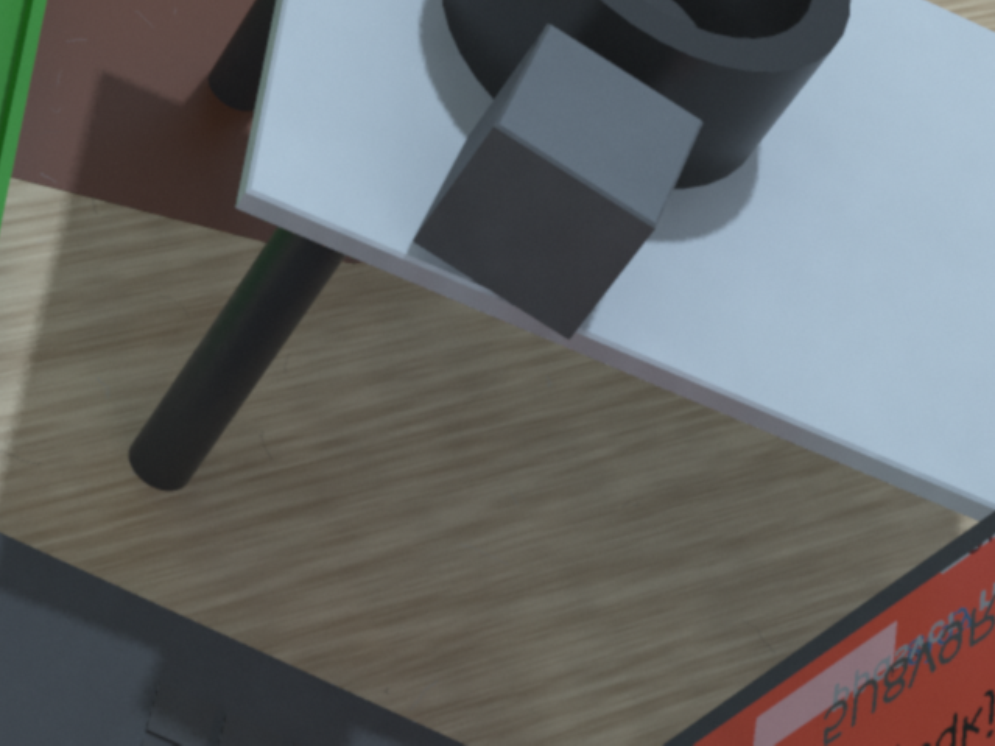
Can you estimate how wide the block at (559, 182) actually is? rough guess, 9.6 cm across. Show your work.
Distance from the camera ≈ 90.2 cm
Edge pixels: (473, 128), (647, 238)
Span in pixels = √((647 − 473)² + (238 − 128)²) = 206 px
Focal length ≈ 3720 px
True span = distance from the camera × span in pixels ÷ focal length = 90.2 × 206 ÷ 3720 = 5.0 cm
